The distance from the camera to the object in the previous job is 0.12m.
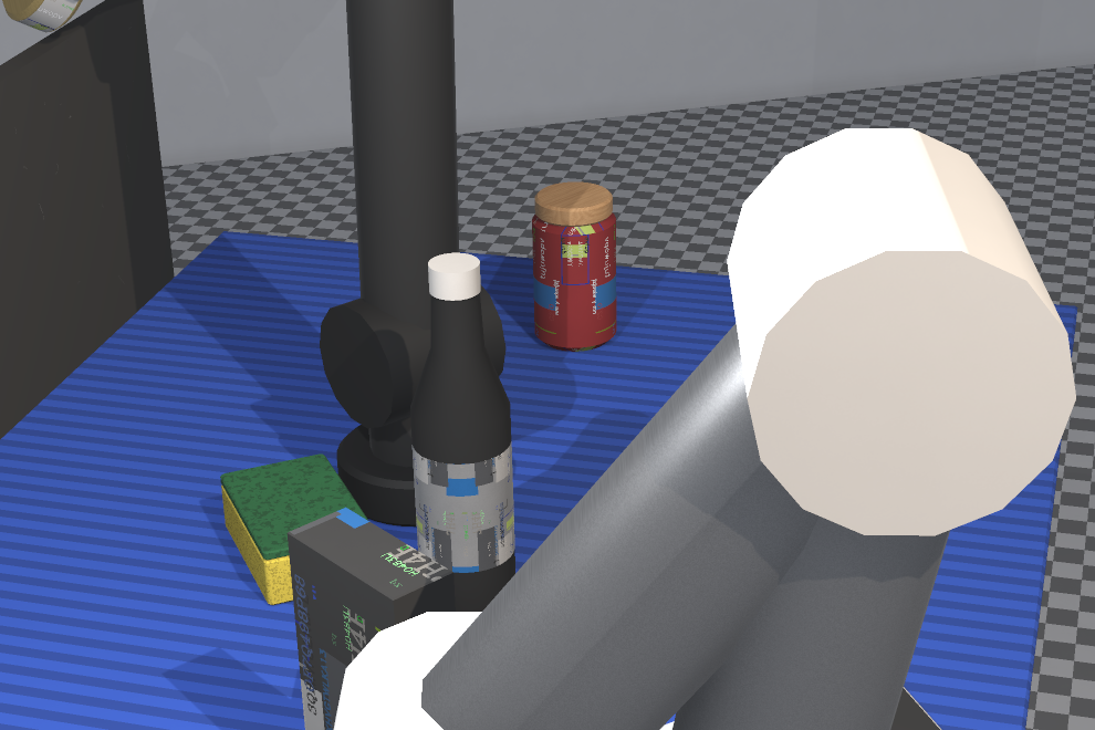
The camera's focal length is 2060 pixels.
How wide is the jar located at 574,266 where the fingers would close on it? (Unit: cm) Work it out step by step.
Distance from the camera ≈ 158.6 cm
Edges: (533, 266), (615, 266)
Apparent size = 615 − 533 = 82 px
Real size = distance from the camera × apparent size ÷ focal length = 158.6 × 82 ÷ 2060 = 6.3 cm
